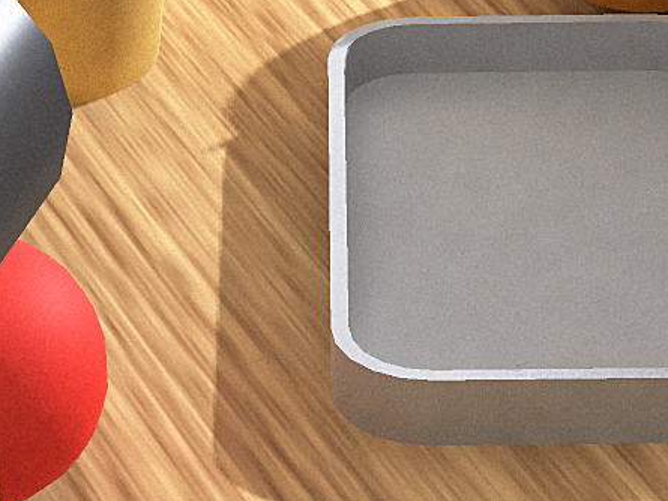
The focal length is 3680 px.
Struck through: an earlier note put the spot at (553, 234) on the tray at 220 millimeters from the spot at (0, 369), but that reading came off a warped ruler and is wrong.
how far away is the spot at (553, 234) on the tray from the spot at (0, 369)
180 millimeters

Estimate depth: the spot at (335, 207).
882 millimeters

